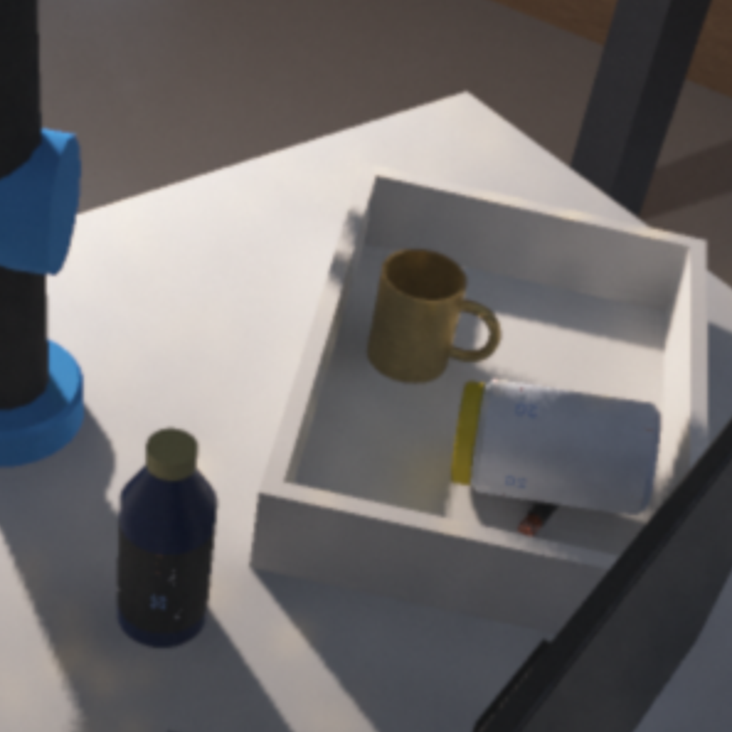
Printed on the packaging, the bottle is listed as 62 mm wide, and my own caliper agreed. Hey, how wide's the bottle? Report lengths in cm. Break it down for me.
Actual size = 6.2 cm (as stated)
So the width is 6.2 cm.
